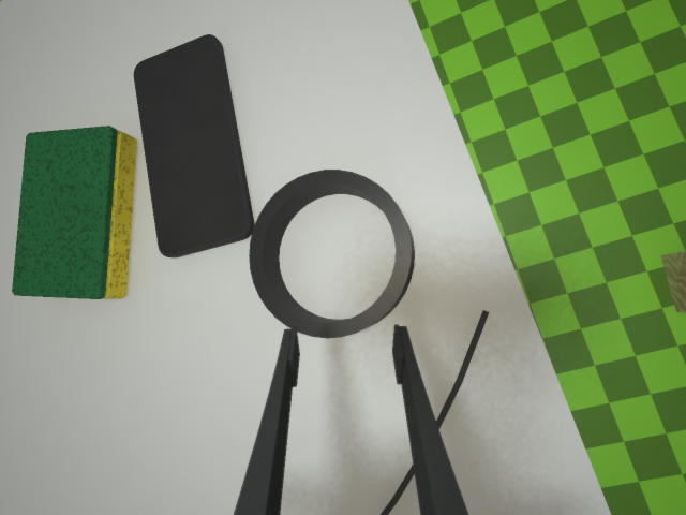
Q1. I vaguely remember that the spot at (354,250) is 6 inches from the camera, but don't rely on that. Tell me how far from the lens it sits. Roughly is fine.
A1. 9 inches

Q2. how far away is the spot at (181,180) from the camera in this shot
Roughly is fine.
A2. 10 inches

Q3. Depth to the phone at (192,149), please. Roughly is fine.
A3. 10 inches

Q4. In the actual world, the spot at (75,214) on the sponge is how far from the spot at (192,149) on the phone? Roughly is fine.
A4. 3 inches

